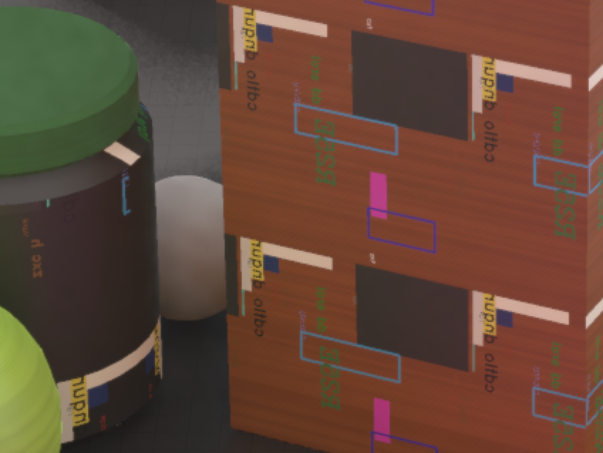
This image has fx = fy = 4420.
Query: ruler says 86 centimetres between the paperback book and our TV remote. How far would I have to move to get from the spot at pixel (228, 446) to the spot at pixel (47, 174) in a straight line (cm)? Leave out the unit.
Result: 9.4
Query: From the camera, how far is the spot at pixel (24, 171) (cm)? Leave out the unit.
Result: 111.8
